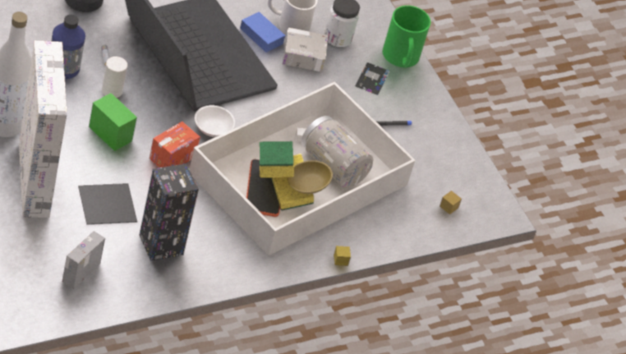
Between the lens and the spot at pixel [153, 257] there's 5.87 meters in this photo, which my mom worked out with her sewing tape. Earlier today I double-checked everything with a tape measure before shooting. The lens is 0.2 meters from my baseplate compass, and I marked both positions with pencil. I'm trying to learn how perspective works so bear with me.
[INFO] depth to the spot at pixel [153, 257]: 5.87 meters
